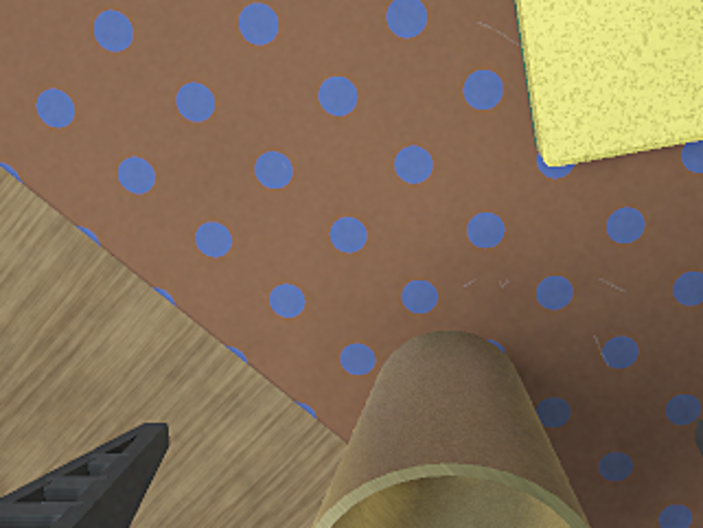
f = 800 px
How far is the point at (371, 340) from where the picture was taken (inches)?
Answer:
The camera is separated from the point at (371, 340) by 10.5 inches.
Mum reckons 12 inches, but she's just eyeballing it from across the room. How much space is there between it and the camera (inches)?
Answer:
Relative to the camera, the point at (371, 340) sits at a depth of 10.5 inches.
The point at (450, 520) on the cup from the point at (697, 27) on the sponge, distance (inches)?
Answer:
The straight-line distance between the point at (450, 520) on the cup and the point at (697, 27) on the sponge is 6.3 inches.
